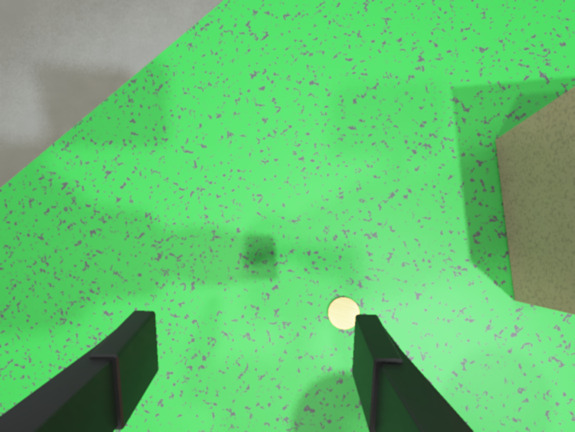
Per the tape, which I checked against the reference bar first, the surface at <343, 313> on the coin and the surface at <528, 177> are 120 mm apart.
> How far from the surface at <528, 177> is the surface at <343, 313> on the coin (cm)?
You said it's 12 centimetres.
